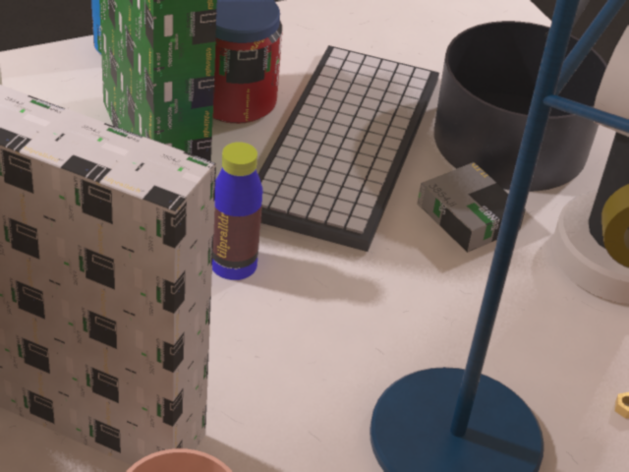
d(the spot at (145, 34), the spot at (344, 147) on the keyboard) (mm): 280
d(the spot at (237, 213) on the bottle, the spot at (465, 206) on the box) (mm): 241
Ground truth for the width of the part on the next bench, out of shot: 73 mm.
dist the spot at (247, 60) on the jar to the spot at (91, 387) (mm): 438
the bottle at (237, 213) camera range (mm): 1082
